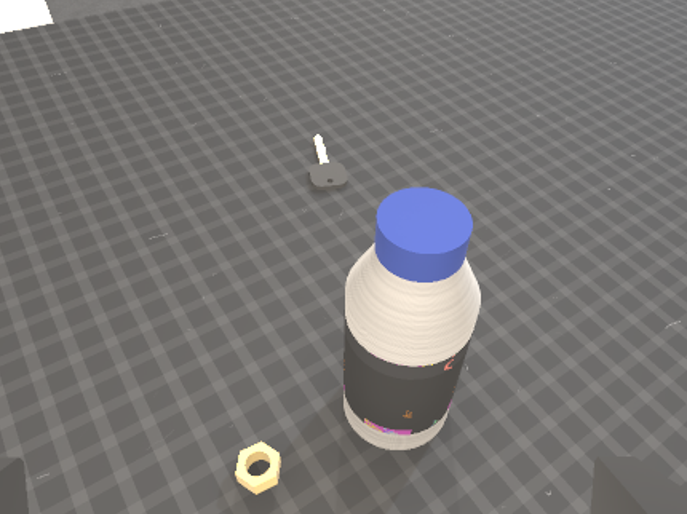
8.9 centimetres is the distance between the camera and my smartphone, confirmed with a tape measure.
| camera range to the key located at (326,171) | 36.4 centimetres |
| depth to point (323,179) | 35.8 centimetres |
